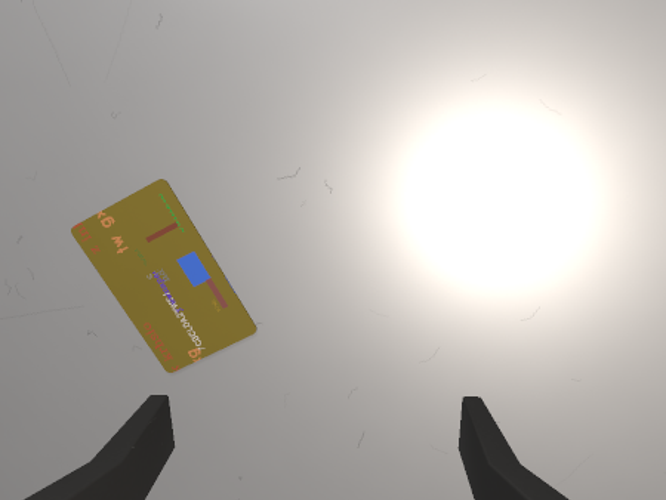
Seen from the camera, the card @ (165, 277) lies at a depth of 8 inches.
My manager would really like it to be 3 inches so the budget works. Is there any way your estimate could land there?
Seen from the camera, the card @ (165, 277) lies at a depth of 8 inches.
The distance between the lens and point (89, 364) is 9 inches.
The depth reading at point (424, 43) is 7 inches.
